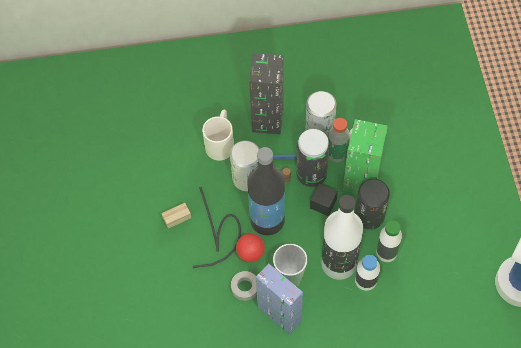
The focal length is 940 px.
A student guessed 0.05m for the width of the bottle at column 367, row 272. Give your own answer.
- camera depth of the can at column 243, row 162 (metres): 2.01
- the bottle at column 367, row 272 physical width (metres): 0.04
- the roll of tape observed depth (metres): 2
